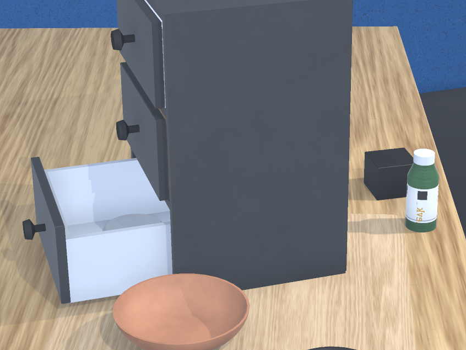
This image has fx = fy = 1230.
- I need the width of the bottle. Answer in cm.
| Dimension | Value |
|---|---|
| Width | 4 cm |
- 4 cm
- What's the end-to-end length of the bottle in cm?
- 11 cm
